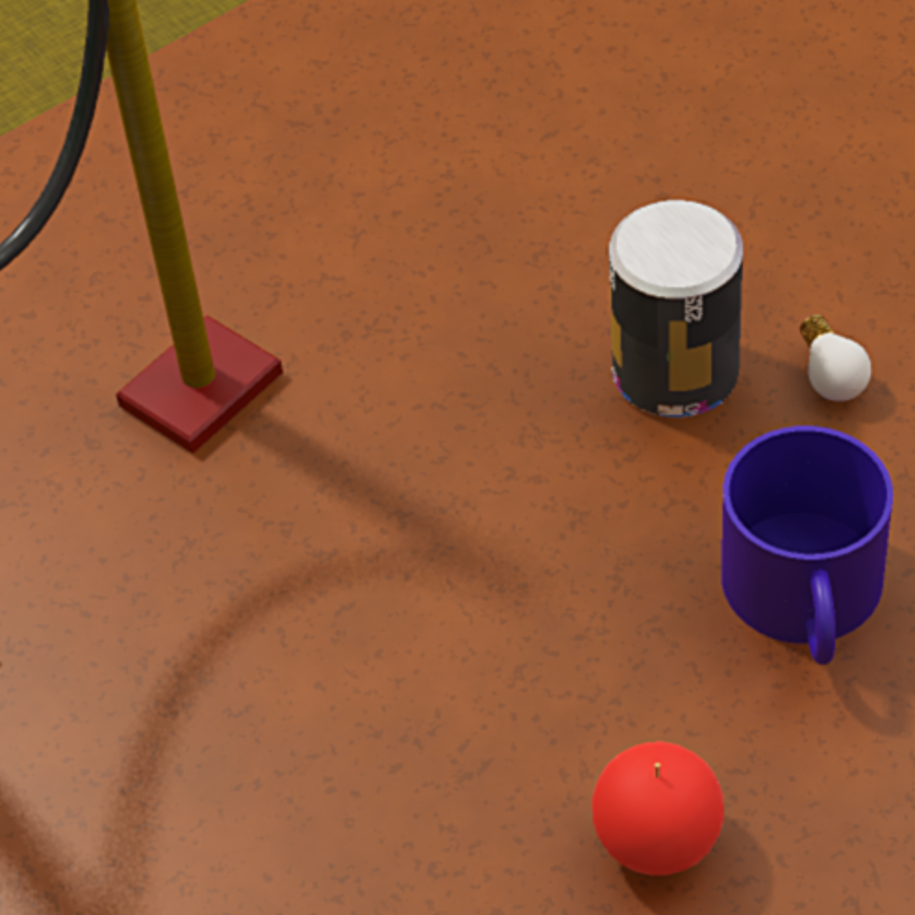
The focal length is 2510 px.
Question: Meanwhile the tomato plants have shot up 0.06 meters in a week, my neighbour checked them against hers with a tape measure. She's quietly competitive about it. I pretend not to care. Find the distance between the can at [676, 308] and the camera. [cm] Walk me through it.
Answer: Physical size ≈ 12.3 cm
Edge pixels: (676, 202), (676, 415)
Size in the image = 415 − 202 = 213 px
Distance from the camera = focal length × physical size / size in the image = 2510 × 12.3 / 213 = 144.9 cm
